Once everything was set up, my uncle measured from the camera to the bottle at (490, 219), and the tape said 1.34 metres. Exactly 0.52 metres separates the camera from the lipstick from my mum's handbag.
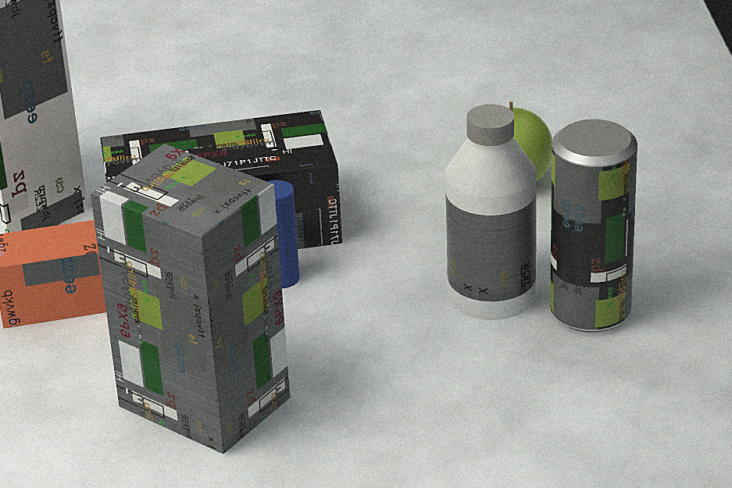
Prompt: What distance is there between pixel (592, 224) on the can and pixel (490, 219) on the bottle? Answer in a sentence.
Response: I get 0.07 metres.

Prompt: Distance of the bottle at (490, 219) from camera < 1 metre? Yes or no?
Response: No

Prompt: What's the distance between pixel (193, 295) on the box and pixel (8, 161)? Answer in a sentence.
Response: It comes to 0.28 metres.

